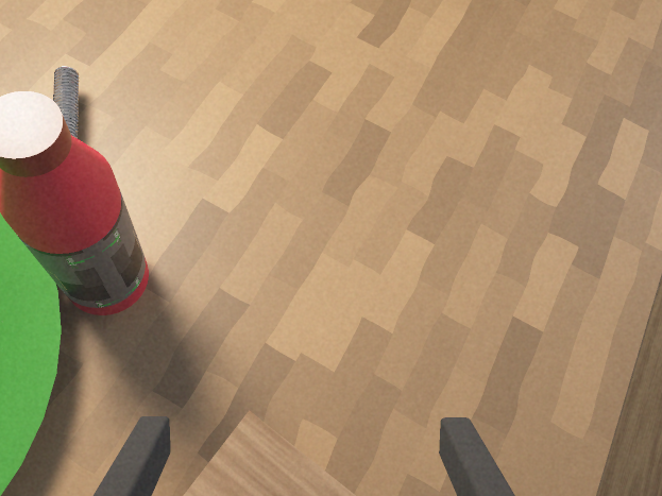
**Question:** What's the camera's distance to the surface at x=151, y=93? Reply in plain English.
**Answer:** The depth of the surface at x=151, y=93 is 0.41 m.

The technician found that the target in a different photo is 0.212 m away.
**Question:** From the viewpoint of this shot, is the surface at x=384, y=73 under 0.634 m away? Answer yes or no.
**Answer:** yes

